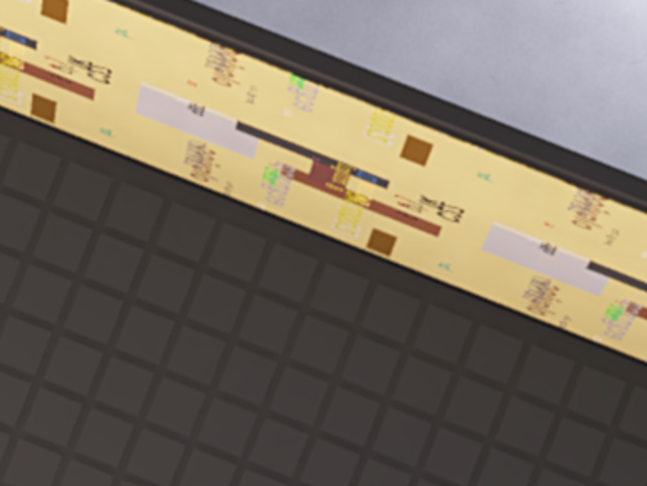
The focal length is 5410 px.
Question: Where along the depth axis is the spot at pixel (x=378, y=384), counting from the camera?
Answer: 1.86 m.

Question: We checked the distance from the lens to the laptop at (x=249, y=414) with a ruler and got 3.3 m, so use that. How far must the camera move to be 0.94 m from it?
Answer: 2.36 m.

